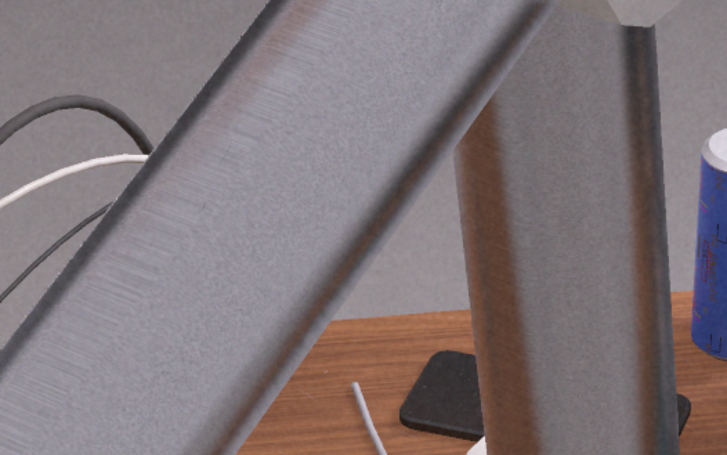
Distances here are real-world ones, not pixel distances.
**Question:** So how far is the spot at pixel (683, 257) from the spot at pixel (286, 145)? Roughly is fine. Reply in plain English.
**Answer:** I'd say 251 cm.

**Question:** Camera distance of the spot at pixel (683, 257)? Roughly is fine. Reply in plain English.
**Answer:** The depth is 355 cm.

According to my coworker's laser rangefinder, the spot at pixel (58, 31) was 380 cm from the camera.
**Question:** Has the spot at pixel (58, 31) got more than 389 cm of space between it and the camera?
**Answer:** no

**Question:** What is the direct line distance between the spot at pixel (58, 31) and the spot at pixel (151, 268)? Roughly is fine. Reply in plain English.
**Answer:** I get 283 cm.

